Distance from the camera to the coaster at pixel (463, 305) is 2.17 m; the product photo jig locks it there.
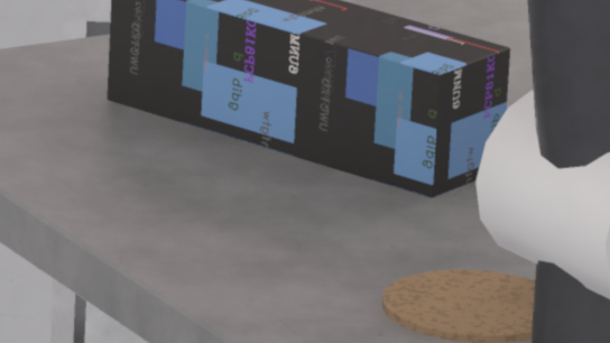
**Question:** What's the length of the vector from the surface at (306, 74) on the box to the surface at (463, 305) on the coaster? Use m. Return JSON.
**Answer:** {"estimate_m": 0.18}

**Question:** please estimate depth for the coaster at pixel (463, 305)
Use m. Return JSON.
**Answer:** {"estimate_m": 2.17}

